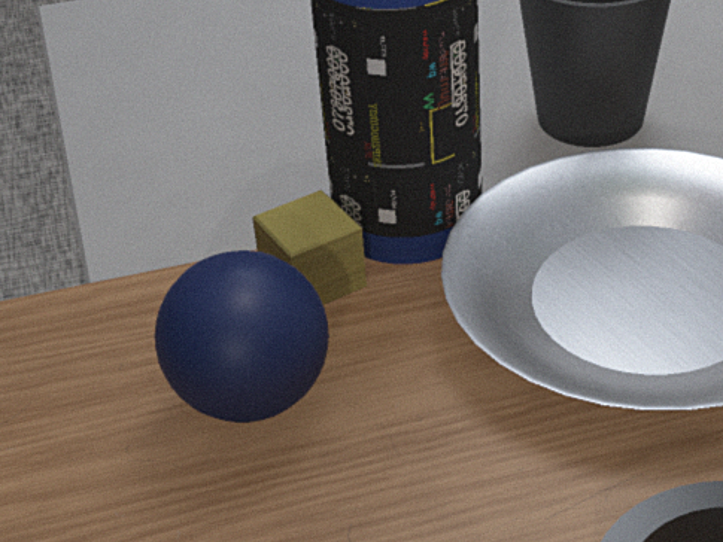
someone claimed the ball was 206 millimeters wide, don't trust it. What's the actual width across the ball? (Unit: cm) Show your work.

Distance ≈ 56.1 cm
Edge pixels: (155, 336), (328, 336)
Apparent size = 328 - 155 = 173 px
Focal length ≈ 1480 px
Real size = distance × apparent size / focal length = 56.1 × 173 / 1480 = 6.6 cm
